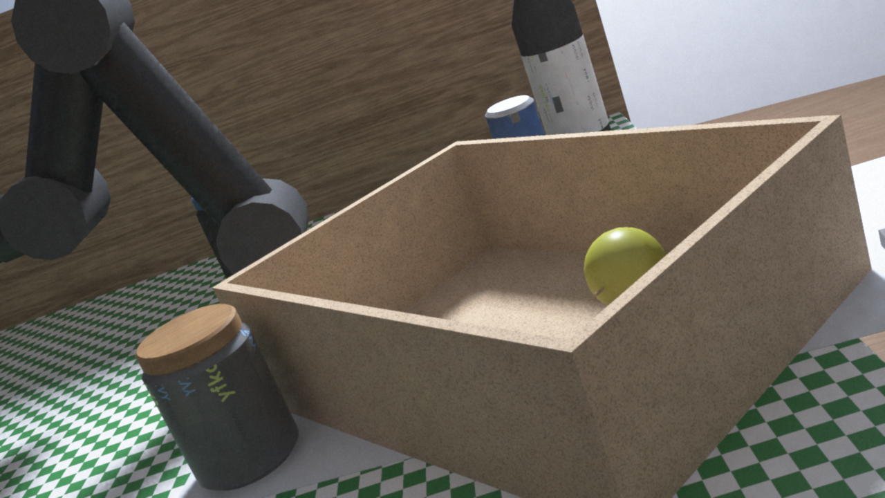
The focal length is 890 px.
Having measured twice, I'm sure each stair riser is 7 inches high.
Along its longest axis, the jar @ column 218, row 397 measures 5 inches.
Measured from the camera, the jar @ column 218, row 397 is 25 inches away.
